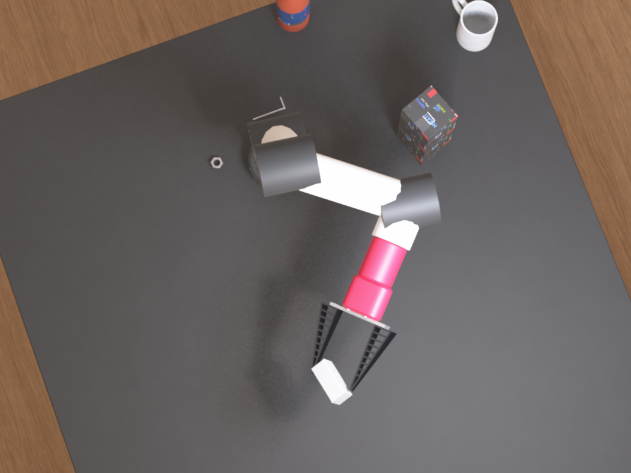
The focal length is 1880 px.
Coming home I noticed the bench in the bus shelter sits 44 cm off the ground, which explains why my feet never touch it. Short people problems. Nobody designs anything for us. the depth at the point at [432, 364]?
334 cm
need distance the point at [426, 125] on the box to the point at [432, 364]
44 cm
